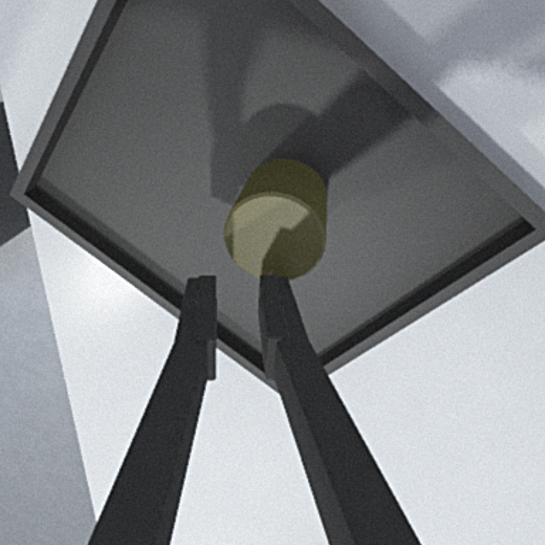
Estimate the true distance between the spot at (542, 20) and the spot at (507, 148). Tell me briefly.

About 4 cm, straight-line.

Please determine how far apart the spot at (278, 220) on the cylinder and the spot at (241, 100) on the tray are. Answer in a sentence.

They're about 6 cm apart.

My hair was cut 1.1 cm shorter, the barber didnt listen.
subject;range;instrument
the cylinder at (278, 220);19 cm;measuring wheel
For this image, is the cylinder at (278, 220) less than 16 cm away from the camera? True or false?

False.

